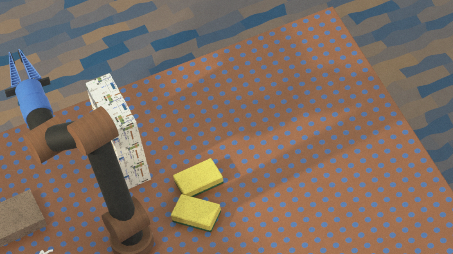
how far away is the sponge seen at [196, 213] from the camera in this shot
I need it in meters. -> about 3.18 metres
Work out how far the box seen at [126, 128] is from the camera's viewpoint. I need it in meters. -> about 3.13 metres
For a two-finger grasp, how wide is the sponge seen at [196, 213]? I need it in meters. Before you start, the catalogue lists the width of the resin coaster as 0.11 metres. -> about 0.07 metres
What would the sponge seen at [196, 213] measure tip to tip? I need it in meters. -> about 0.1 metres
